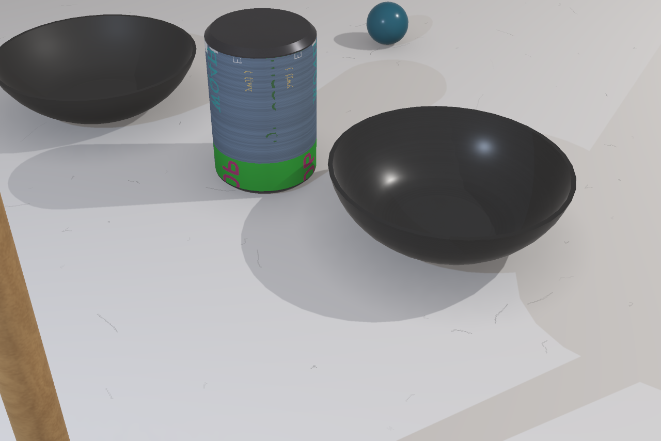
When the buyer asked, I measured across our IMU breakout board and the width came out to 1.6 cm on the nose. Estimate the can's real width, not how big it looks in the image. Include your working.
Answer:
Depth ≈ 53.9 cm
Endpoints: (209, 100), (316, 100)
Size in pixels = 316 - 209 = 107 px
Focal length ≈ 800 px
Physical size = depth · size in pixels / focal length = 53.9 · 107 / 800 = 7.2 cm
